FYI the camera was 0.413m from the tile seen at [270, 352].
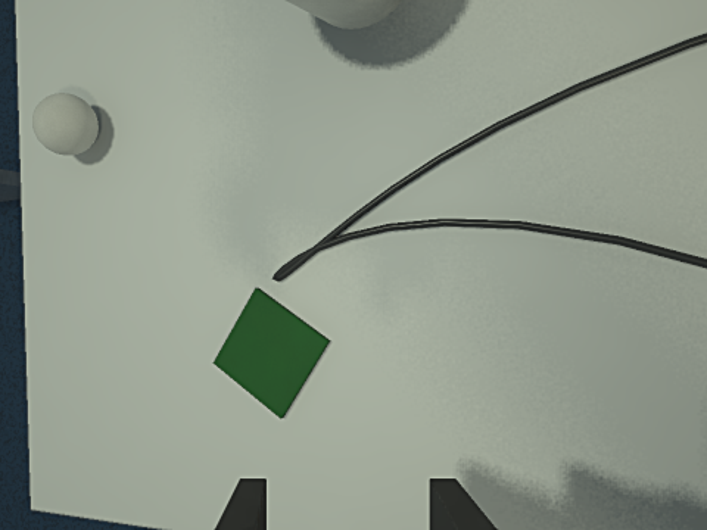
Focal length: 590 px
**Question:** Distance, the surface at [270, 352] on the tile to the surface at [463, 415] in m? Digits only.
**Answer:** 0.137

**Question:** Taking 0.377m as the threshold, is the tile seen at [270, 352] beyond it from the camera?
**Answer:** Yes

